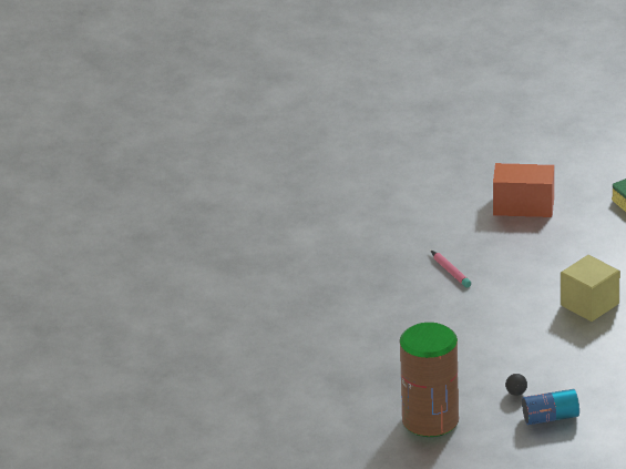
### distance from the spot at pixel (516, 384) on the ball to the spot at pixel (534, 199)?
Estimated: 0.37 m.

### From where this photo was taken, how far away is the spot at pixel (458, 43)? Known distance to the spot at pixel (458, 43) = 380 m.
I think there's been a mix-up: it looks like 5.33 m, not 380 m.

